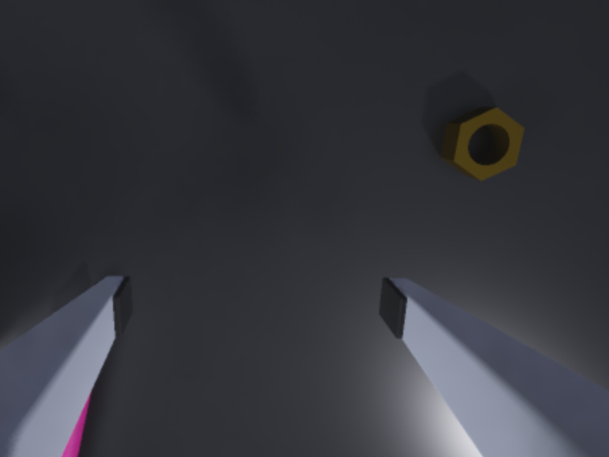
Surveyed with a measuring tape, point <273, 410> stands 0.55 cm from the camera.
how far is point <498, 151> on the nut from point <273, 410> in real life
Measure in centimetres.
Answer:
About 16.2 cm.
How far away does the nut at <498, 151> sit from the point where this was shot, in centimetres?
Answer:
About 21.5 cm.
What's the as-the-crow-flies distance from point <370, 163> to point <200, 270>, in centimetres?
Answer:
About 9.1 cm.
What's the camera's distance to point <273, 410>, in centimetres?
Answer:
About 24.2 cm, going by the photo. Is 0.55 cm a typo?
